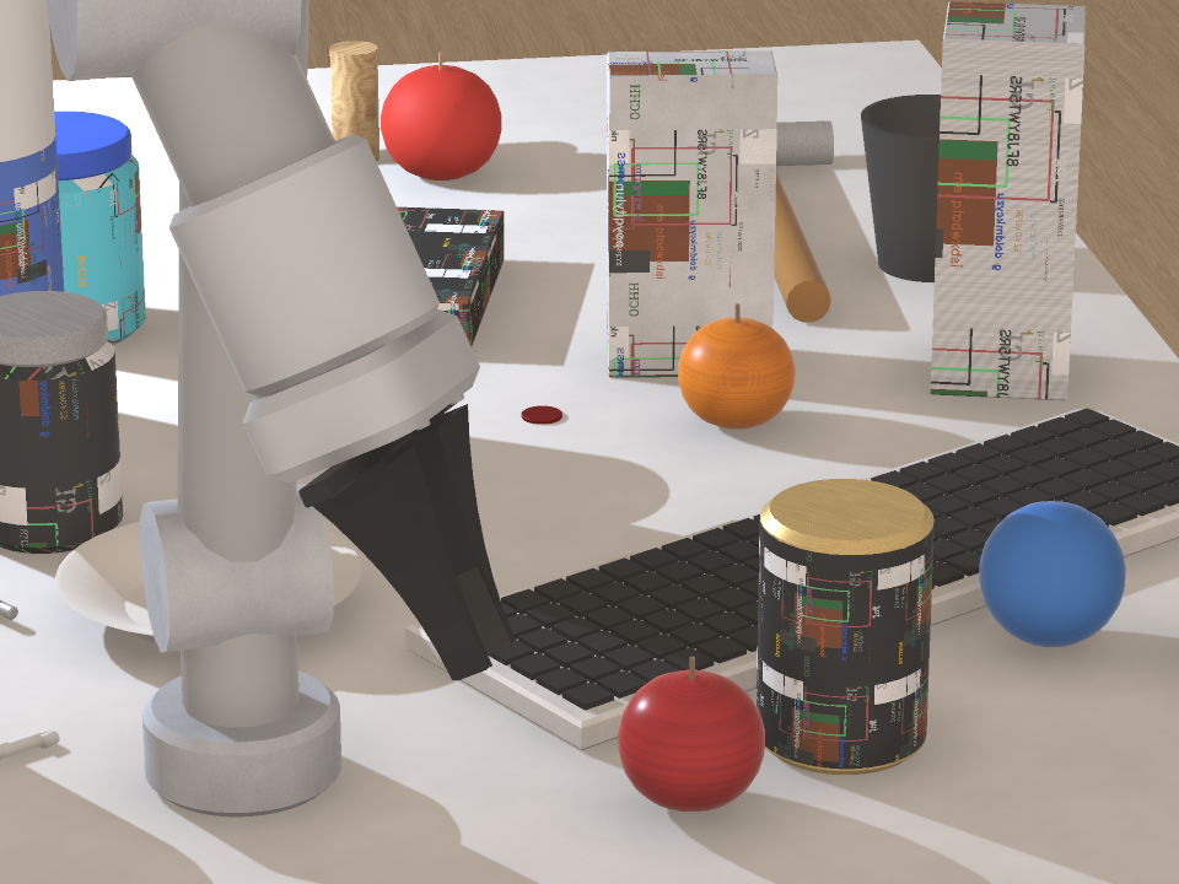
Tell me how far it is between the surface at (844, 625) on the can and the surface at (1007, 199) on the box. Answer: about 0.45 metres
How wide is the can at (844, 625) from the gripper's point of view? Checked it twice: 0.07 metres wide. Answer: 0.07 metres
